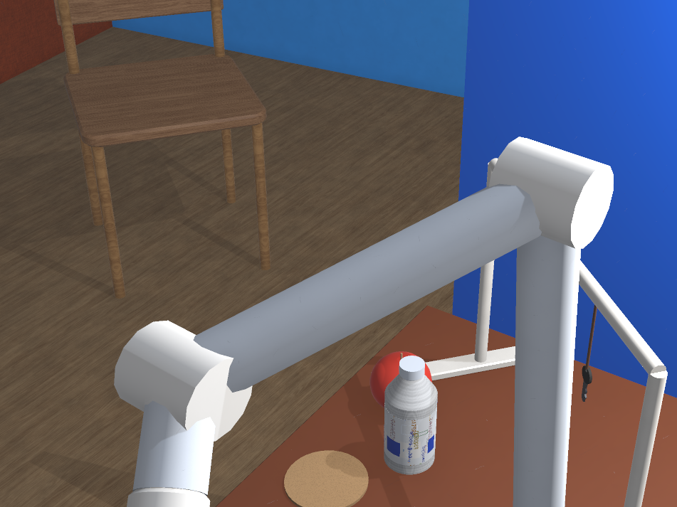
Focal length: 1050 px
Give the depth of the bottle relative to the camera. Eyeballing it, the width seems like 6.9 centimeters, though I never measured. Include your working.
True size ≈ 6.0 cm
Edge pixels: (384, 414), (435, 415)
Size in pixels = √((435 − 384)² + (415 − 414)²) = 51 px
Distance = focal length × true size ÷ size in pixels = 1050 × 6.0 ÷ 51 = 123.5 cm
